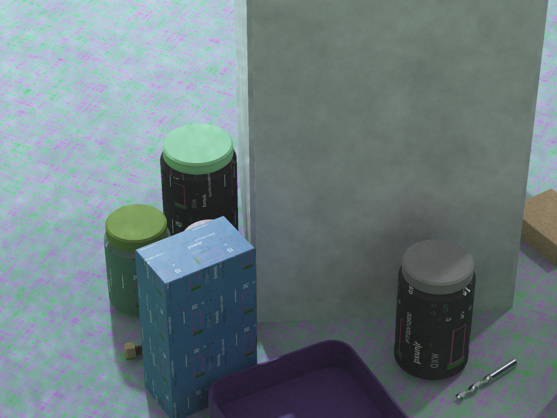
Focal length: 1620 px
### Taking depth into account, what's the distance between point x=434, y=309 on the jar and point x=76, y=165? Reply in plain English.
Going straight from point x=434, y=309 on the jar to point x=76, y=165 covers 0.54m.

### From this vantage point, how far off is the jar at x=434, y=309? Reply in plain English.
Along the camera's viewing axis, the jar at x=434, y=309 is 1.54m out.

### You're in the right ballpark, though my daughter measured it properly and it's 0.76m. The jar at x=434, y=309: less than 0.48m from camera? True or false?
false

